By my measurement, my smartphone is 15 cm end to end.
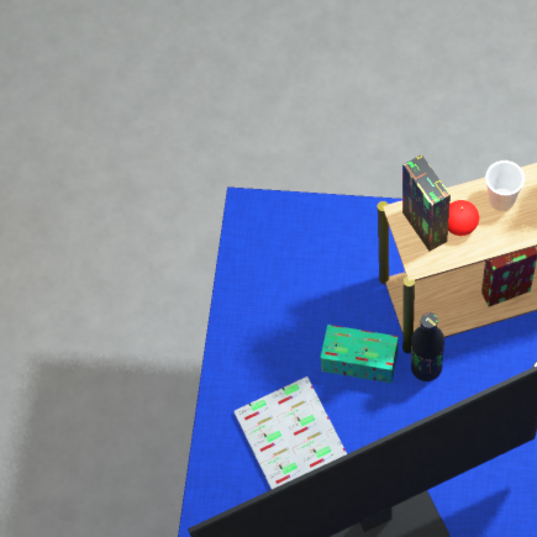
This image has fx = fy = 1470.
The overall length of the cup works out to 9 cm.
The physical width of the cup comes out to 6 cm.
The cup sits 260 cm from the camera.
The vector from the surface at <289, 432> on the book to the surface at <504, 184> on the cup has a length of 61 cm.
